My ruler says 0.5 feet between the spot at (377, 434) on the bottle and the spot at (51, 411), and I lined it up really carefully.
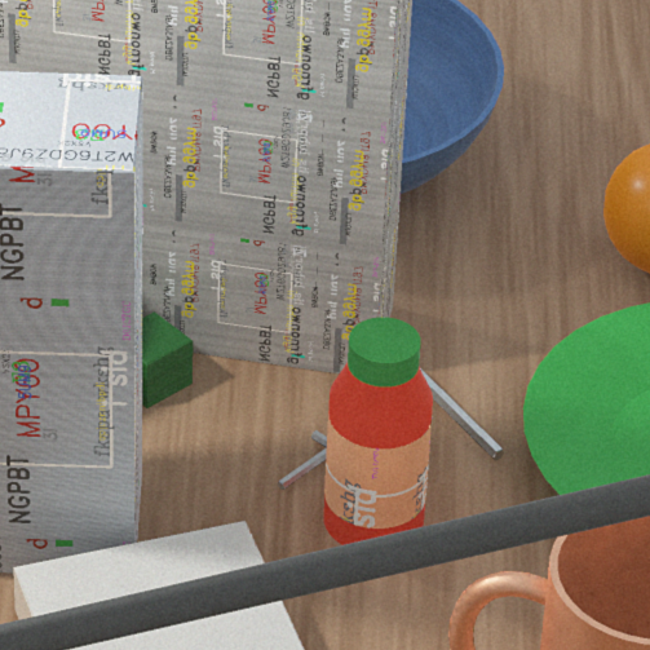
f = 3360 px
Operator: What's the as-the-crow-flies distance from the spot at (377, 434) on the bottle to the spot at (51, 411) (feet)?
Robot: 0.5 feet
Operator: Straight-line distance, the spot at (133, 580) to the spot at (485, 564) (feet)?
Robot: 0.6 feet
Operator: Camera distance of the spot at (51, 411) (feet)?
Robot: 5 feet
